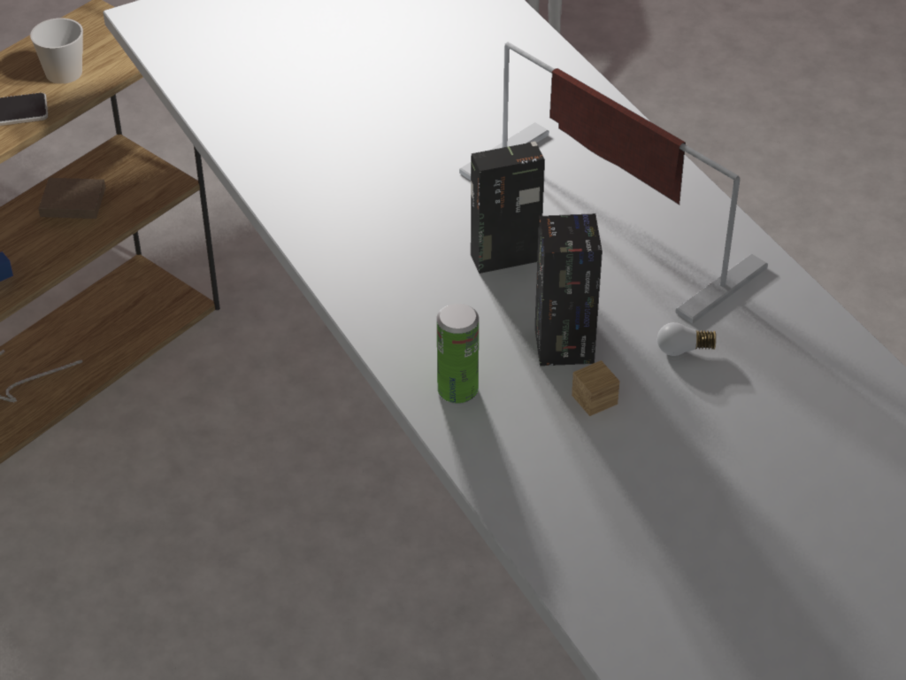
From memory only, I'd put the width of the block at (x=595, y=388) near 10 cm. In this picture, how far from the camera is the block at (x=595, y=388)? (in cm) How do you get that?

Actual span ≈ 6.2 cm
Endpoints: (573, 397), (616, 379)
Span in pixels = sqrt((616 - 573)^2 + (397 - 379)^2) = 47 px
Focal length ≈ 1830 px
Distance from the camera = focal length * actual span / span in pixels = 1830 * 6.2 / 47 = 241.4 cm
